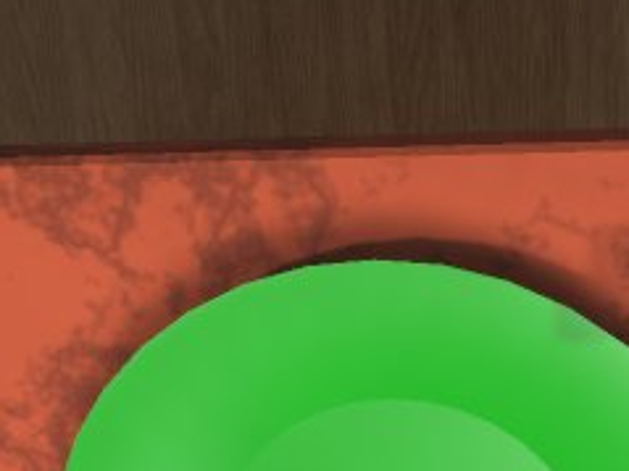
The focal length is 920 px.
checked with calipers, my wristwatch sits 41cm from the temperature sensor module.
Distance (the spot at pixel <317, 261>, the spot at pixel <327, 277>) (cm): 1.5
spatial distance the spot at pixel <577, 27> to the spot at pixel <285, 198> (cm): 80
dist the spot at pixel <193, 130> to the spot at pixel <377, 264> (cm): 88
